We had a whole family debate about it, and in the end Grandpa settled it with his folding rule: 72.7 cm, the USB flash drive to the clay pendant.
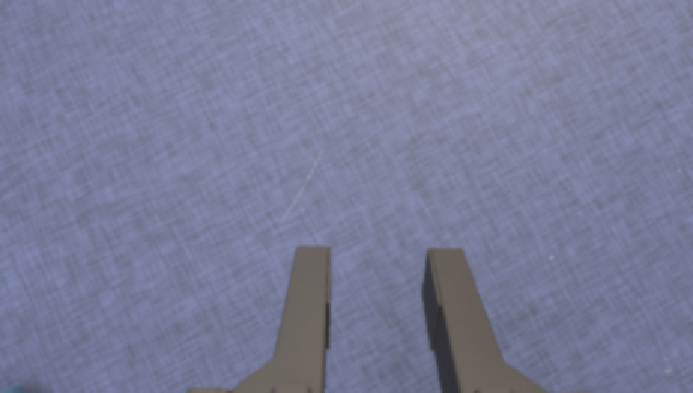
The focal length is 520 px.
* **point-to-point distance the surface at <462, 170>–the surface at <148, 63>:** 16.9 cm
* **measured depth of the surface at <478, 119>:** 26.5 cm
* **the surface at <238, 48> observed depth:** 26.1 cm
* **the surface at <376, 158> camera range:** 26.2 cm
